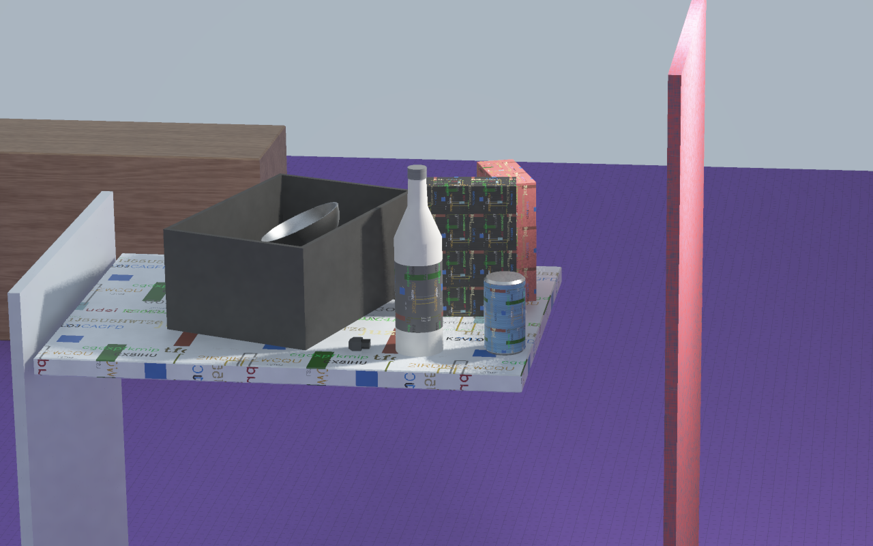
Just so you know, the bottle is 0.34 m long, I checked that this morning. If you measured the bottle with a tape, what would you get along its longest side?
The answer is 0.34 m.

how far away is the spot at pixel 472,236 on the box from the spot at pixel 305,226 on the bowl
Straight line: 0.36 m.

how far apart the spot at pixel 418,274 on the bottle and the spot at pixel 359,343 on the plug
Straight line: 0.18 m.

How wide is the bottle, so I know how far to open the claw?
0.08 m wide.

